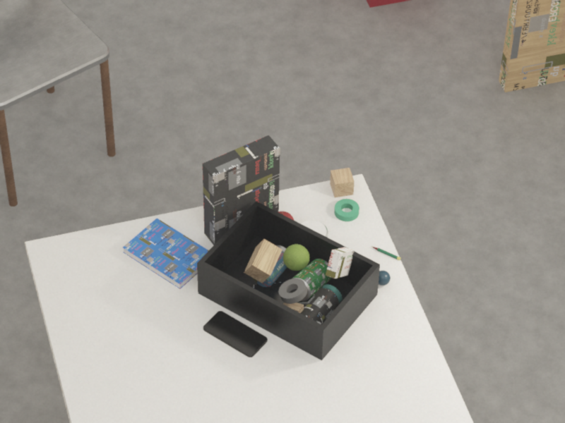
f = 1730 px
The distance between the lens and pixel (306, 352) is 4.31 m.
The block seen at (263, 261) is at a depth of 4.34 m.
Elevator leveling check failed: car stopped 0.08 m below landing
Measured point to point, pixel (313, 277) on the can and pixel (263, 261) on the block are 0.14 m apart.
